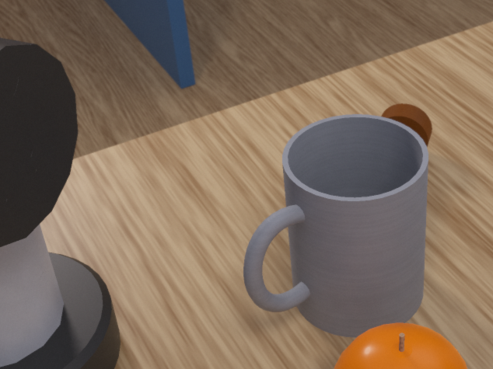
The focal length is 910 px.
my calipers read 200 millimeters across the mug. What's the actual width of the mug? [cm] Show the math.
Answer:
Actual size = 20.0 cm (your figure)
No estimate is needed, so the answer is 20.0 cm.
